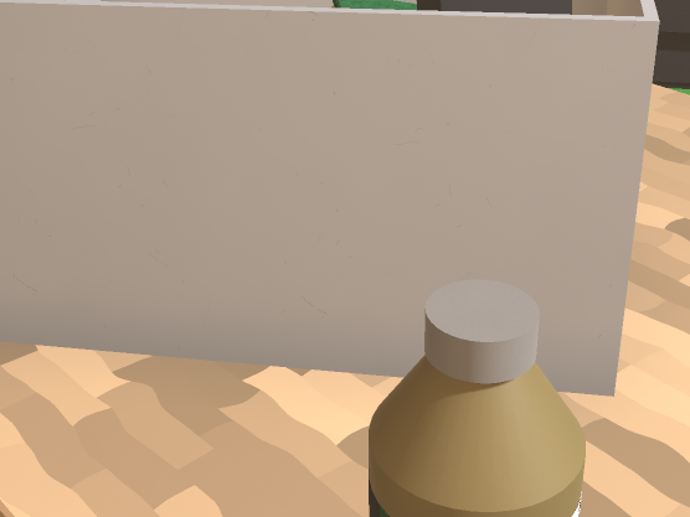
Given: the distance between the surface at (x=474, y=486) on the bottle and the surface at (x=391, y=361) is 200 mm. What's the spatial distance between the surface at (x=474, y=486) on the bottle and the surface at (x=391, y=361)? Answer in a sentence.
The straight-line distance between the surface at (x=474, y=486) on the bottle and the surface at (x=391, y=361) is 200 mm.
